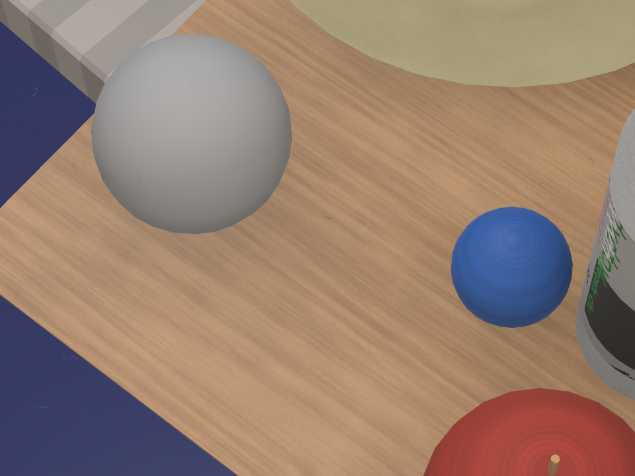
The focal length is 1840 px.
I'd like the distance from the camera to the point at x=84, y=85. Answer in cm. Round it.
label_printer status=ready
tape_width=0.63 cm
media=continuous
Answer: 69 cm
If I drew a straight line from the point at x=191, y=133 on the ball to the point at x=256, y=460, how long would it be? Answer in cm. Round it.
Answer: 11 cm
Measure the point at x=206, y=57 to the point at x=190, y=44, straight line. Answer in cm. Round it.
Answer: 1 cm
